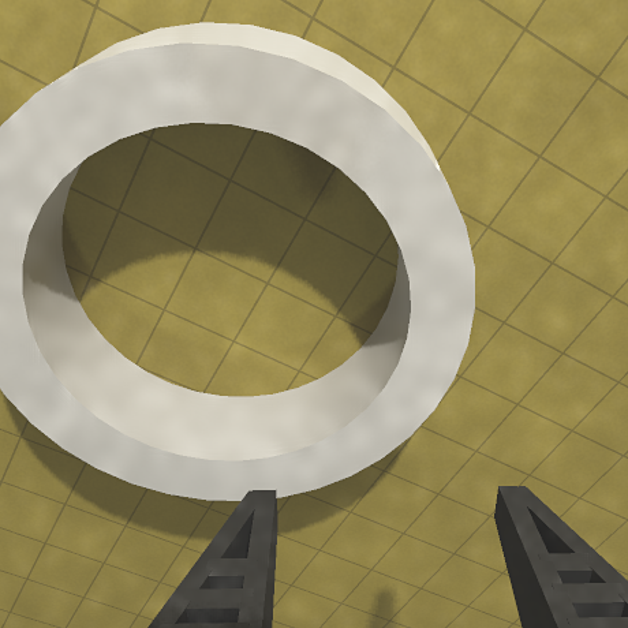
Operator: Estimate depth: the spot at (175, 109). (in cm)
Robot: 11.6 centimetres
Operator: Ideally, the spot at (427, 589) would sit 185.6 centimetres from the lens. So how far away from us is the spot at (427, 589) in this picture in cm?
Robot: 21.4 centimetres
